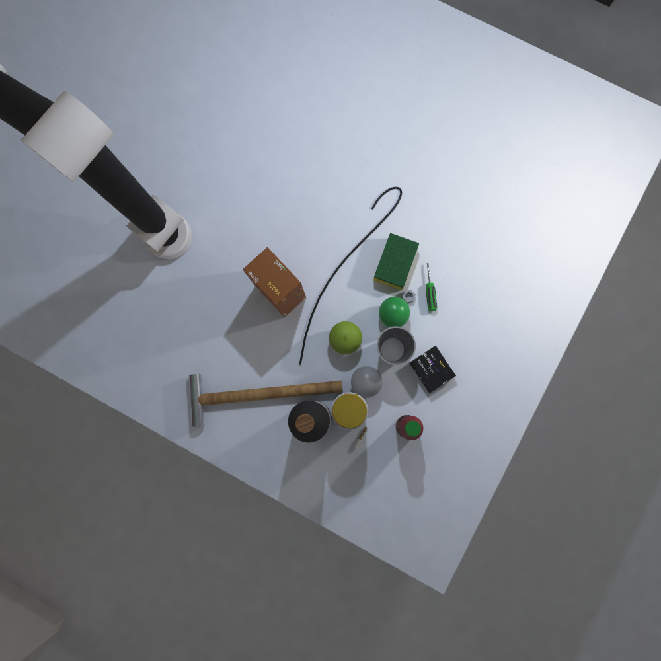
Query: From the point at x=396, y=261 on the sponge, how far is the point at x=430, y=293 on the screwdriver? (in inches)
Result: 4
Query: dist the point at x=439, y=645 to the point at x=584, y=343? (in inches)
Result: 45.6
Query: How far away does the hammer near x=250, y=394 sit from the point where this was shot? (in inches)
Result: 48.9
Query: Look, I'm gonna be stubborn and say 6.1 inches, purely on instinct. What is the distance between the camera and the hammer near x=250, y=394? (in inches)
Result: 48.9
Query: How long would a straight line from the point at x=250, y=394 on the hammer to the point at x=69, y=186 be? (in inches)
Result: 25
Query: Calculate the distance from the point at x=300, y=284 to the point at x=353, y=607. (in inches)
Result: 53.4
